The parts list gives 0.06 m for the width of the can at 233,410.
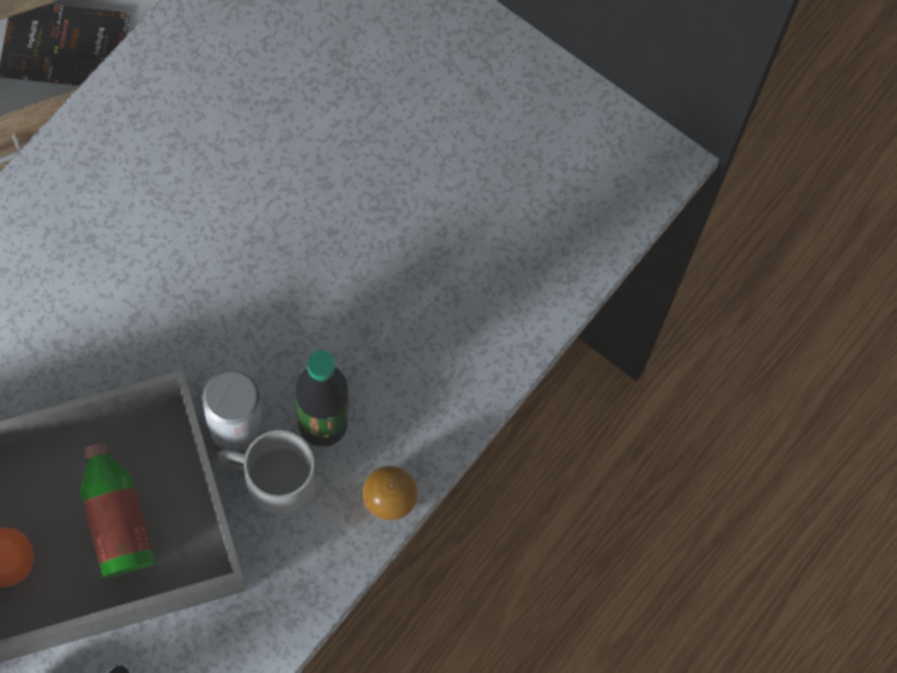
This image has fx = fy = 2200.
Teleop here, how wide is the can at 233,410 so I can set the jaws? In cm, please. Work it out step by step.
Physical size ≈ 6.0 cm (from the question)
So the width is 6.0 cm.
